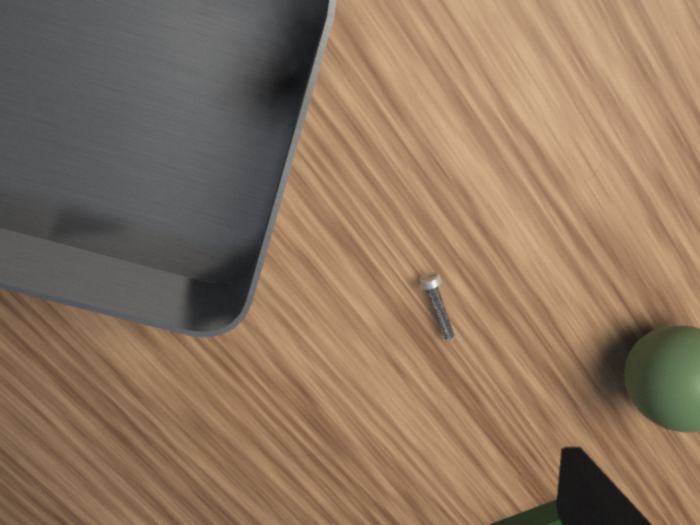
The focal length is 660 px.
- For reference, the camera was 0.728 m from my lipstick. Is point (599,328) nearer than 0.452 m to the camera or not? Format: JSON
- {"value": true}
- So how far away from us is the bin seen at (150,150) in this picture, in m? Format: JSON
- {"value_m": 0.326}
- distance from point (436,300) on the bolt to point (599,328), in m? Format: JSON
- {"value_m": 0.099}
